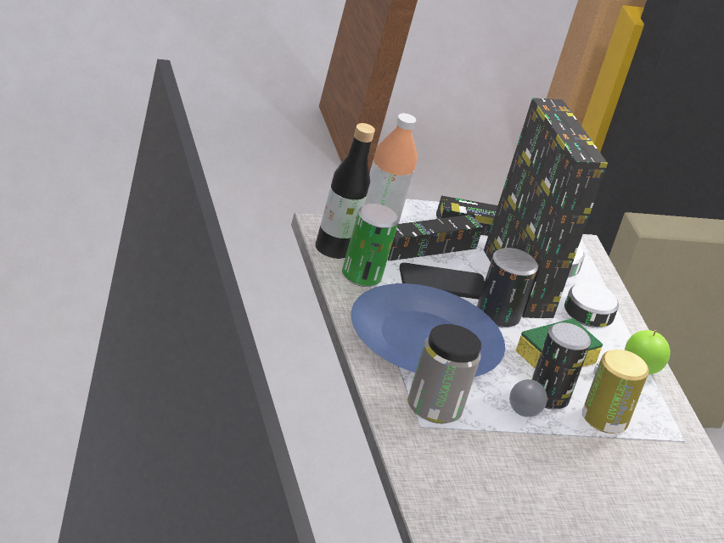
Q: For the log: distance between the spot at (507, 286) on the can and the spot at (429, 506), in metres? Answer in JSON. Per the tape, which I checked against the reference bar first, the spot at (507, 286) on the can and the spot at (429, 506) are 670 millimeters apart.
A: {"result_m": 0.67}
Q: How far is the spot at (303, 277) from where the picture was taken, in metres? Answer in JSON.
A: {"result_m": 6.78}
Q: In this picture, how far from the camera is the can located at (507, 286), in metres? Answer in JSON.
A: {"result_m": 4.43}
